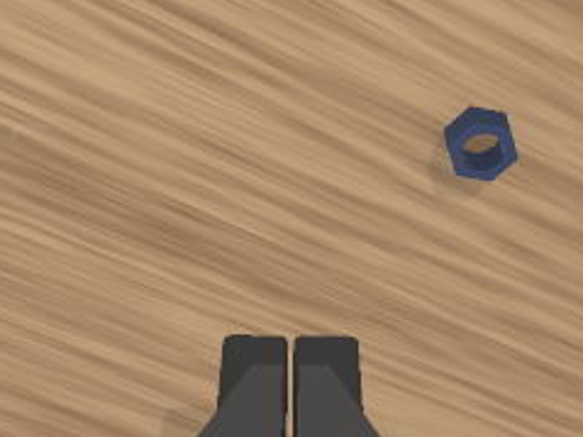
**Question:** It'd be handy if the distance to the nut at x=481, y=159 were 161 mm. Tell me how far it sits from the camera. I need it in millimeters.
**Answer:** Somewhere near 148 mm.

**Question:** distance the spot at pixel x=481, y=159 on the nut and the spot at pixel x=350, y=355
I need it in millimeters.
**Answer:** It's about 44 mm.

